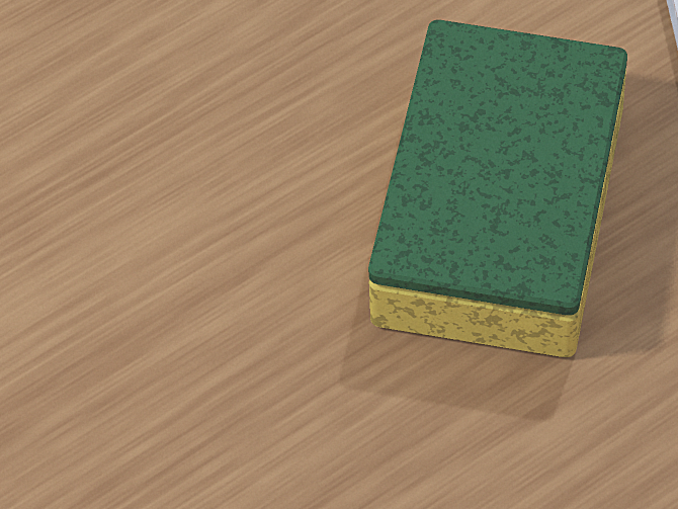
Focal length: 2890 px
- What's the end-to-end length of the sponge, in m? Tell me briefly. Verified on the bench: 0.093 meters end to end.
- 0.093 meters end to end.
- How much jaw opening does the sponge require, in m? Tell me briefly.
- 0.06 meters wide.
